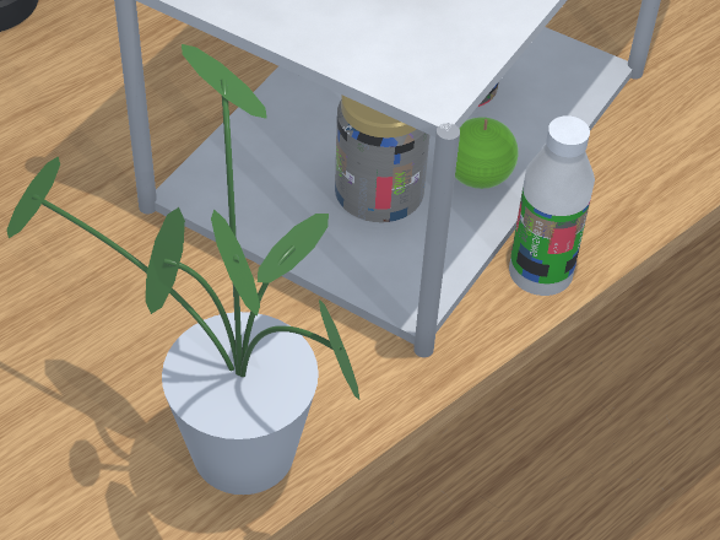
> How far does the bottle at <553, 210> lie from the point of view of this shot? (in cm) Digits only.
111
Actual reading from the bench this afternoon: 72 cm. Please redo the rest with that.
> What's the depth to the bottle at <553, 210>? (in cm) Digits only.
72
